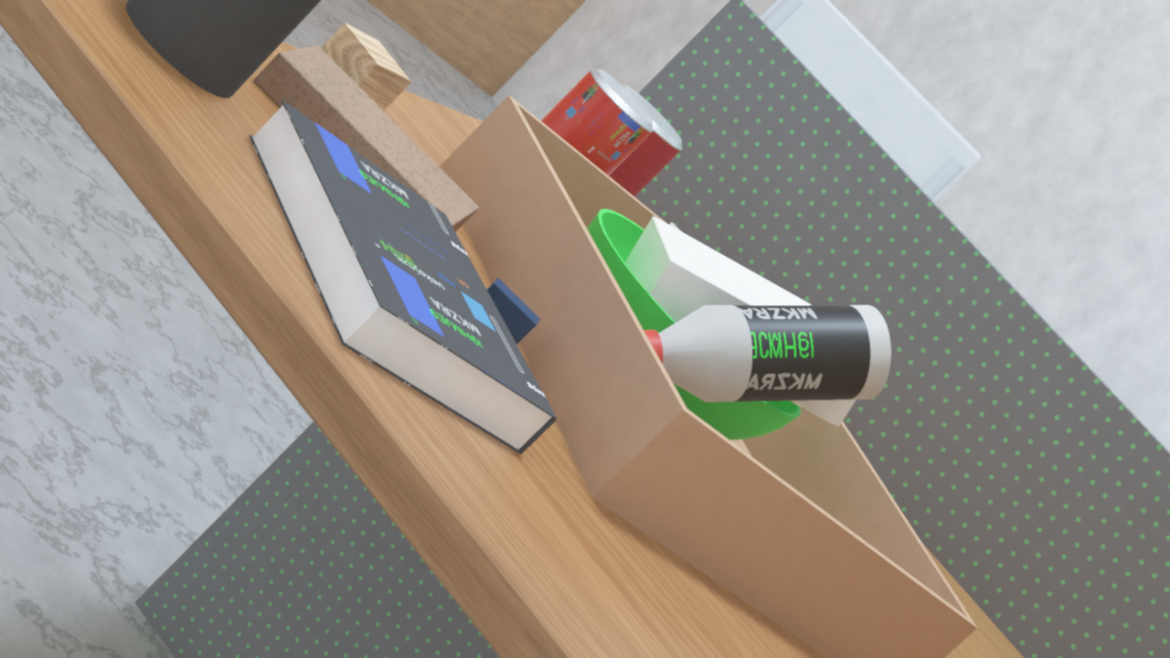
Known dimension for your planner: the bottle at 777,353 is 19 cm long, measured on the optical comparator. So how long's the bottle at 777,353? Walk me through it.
True size ≈ 19.0 cm (from the question)
No estimate is needed, so the answer is 19.0 cm.
